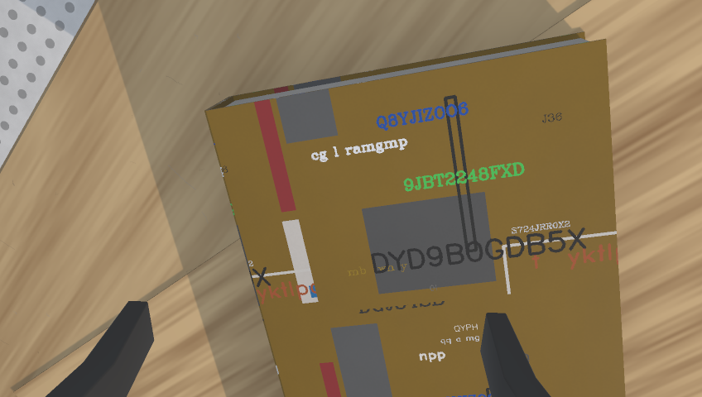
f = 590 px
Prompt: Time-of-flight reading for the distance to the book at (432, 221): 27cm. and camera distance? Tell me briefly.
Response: Using the given value, 27cm.

